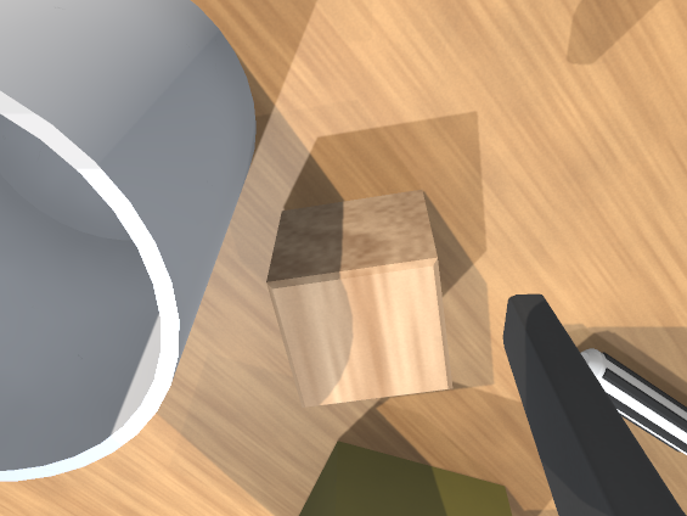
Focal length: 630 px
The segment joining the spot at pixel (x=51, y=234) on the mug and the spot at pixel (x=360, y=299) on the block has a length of 3.9 in.
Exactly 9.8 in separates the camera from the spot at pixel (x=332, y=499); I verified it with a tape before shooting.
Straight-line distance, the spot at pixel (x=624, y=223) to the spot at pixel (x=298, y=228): 4.4 in.
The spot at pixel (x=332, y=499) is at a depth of 9.8 in.
